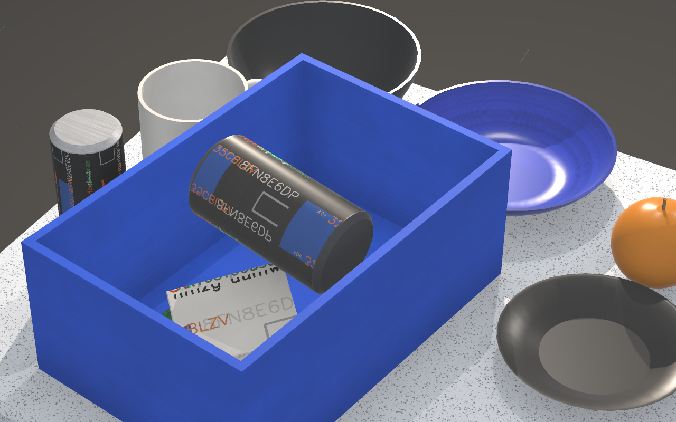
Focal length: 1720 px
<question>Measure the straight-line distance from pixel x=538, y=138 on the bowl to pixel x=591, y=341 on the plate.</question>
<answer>Approx. 24.9 cm.</answer>
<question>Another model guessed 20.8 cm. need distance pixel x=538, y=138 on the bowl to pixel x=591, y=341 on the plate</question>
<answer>Approx. 24.9 cm.</answer>
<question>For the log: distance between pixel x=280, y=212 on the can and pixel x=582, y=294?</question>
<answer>Approx. 26.1 cm.</answer>
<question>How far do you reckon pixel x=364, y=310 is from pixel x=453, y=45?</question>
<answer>Approx. 172.5 cm.</answer>
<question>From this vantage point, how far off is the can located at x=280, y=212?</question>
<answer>Approx. 117.8 cm.</answer>
